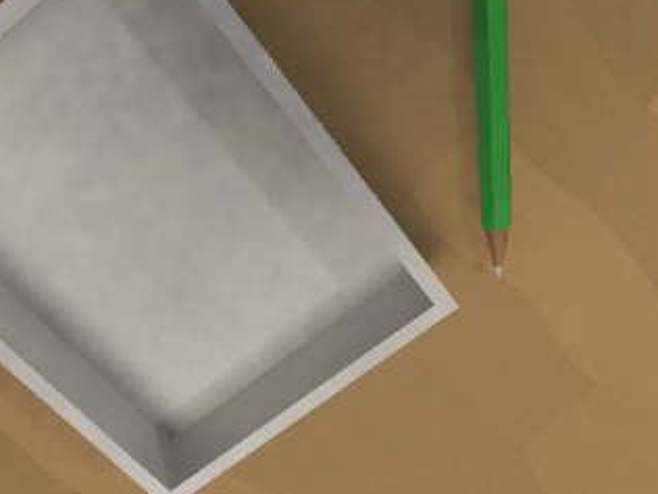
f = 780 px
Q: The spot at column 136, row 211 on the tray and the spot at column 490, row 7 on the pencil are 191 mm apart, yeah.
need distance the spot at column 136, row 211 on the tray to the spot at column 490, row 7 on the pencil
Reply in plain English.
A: A straight line from the spot at column 136, row 211 on the tray to the spot at column 490, row 7 on the pencil would be 191 mm long.
